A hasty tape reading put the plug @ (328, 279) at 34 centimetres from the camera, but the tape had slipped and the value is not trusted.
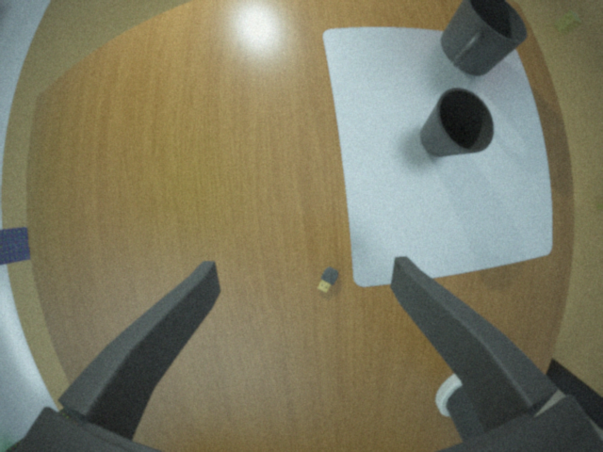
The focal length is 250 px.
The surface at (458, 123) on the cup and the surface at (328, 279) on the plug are 24.1 centimetres apart.
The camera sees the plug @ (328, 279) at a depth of 28.6 centimetres.
